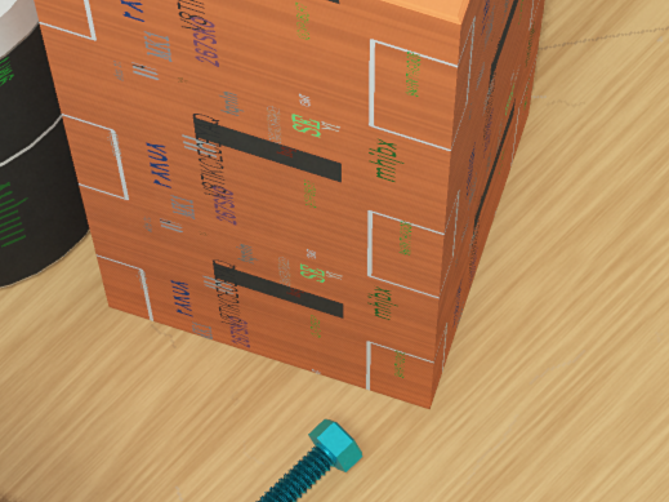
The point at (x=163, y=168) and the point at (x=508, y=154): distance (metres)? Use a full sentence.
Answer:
A straight line from the point at (x=163, y=168) to the point at (x=508, y=154) would be 0.106 metres long.
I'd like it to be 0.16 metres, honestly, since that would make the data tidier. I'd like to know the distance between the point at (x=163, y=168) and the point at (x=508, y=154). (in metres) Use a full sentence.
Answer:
Between the point at (x=163, y=168) and the point at (x=508, y=154), the distance is 0.106 metres.
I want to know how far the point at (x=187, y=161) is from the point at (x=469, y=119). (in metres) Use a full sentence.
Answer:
The 3D distance between the point at (x=187, y=161) and the point at (x=469, y=119) comes to 0.056 metres.
